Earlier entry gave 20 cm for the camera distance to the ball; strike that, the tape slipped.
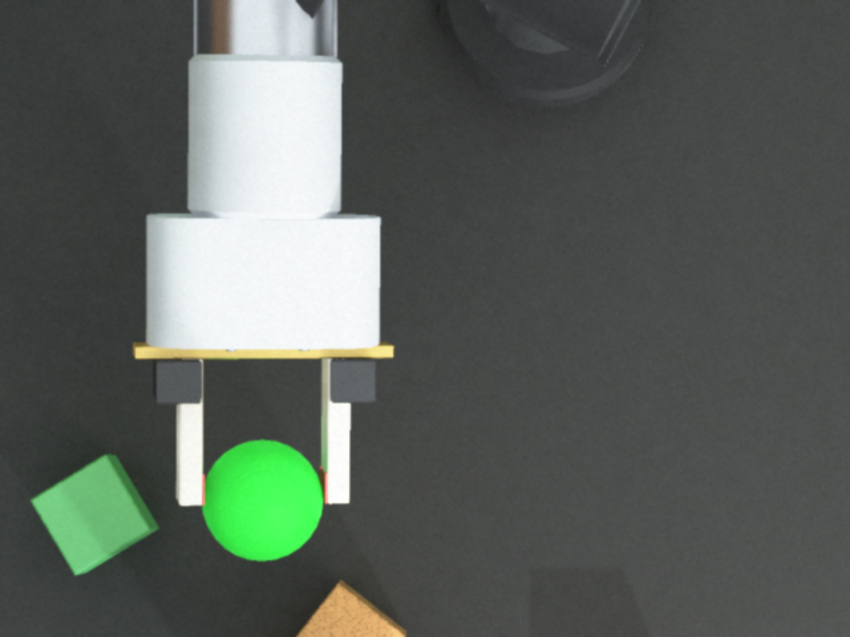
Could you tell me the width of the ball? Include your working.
Depth ≈ 120.6 cm
Opposite edges: (220, 542), (304, 457)
Span in pixels = √((304 − 220)² + (542 − 457)²) = 120 px
Focal length ≈ 2580 px
Real span = depth × span in pixels ÷ focal length = 120.6 × 120 ÷ 2580 = 5.6 cm
